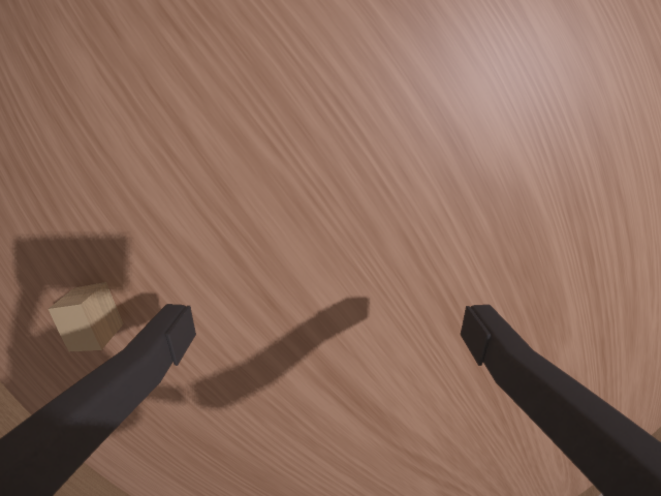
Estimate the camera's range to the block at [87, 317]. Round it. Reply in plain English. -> About 14 centimeters from the camera.
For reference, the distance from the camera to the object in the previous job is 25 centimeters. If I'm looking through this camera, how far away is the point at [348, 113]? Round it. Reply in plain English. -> I'd estimate 14 centimeters.
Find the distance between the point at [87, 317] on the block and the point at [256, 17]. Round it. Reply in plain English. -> My estimate is 17 centimeters.
